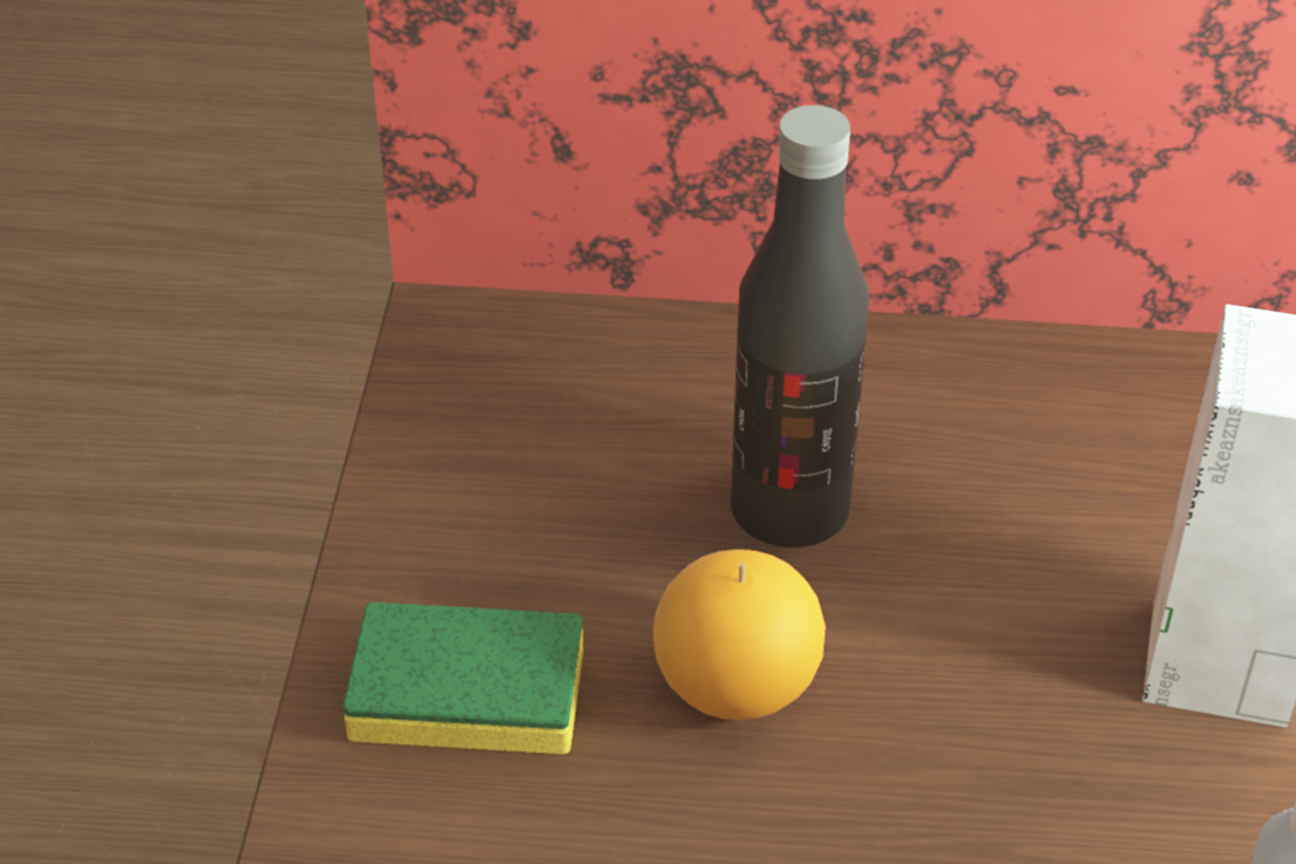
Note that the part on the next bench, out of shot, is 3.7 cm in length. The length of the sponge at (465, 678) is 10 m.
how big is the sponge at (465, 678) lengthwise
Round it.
Roughly 10 cm. The 10 m figure must have the wrong number or unit.

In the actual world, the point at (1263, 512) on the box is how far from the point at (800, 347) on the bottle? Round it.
22 cm

